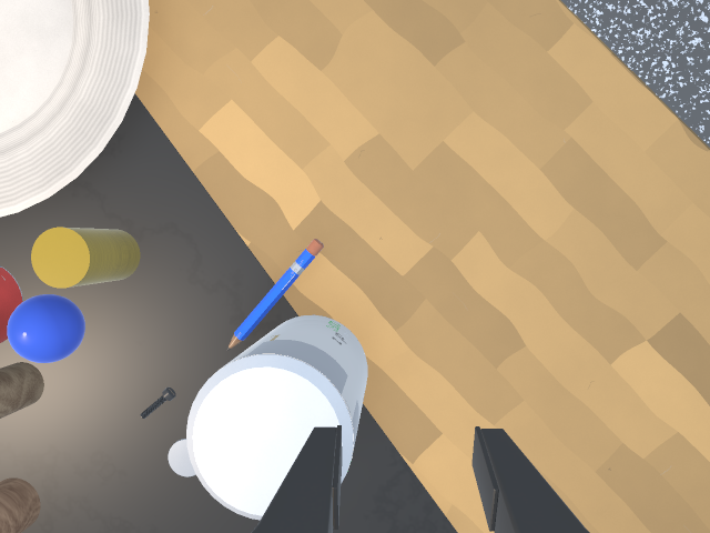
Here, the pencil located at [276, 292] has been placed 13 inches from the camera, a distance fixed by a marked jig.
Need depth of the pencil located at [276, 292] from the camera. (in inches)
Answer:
That's 13 inches.
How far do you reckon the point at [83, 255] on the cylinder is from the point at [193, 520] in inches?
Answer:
I get 7 inches.
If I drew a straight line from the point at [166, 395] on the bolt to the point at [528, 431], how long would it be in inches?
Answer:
It comes to 9 inches.
